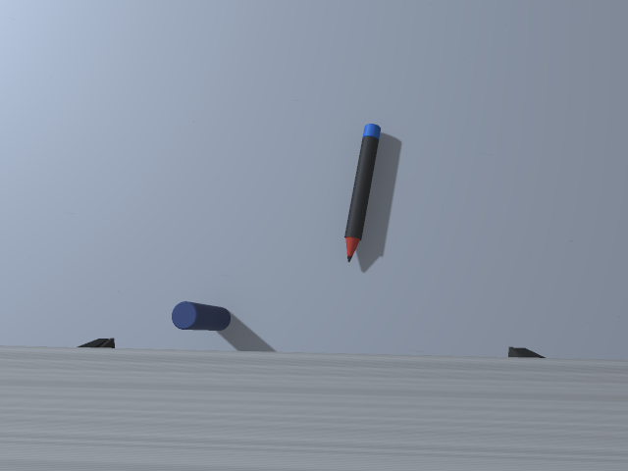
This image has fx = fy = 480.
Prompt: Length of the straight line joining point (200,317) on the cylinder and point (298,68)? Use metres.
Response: The distance is about 0.256 metres.

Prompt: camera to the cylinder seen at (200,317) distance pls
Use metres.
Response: Its depth is about 0.359 metres.

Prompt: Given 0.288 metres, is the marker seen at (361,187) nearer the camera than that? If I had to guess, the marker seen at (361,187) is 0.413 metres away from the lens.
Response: No

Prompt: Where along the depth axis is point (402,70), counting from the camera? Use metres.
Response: Looks like 0.442 metres.

